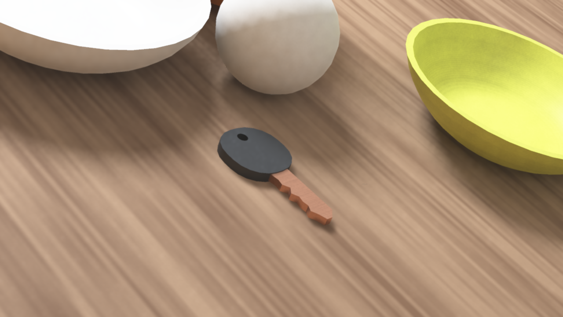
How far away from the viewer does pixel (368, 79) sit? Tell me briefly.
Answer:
Depth: 445 mm.
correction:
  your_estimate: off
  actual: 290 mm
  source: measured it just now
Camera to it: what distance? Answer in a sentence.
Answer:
That's 290 mm.
